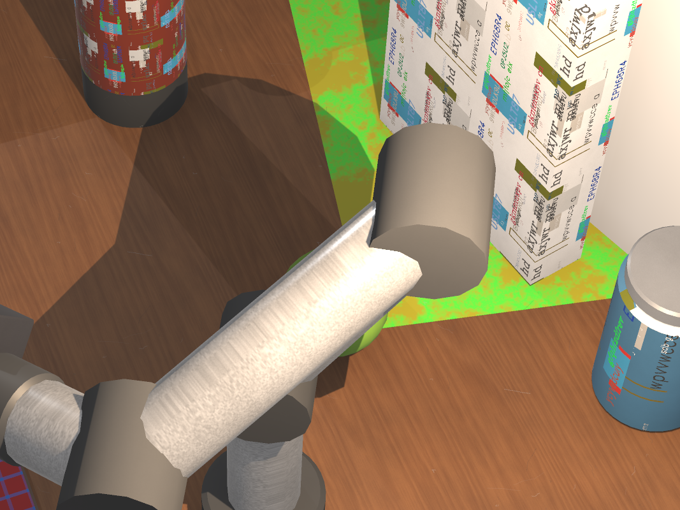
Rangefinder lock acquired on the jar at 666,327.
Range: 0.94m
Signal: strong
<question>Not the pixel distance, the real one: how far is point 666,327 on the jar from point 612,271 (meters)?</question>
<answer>The Euclidean distance from point 666,327 on the jar to point 612,271 measures 0.14m.</answer>
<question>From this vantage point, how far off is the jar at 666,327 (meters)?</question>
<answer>Seen from the camera, the jar at 666,327 lies at a depth of 0.94m.</answer>
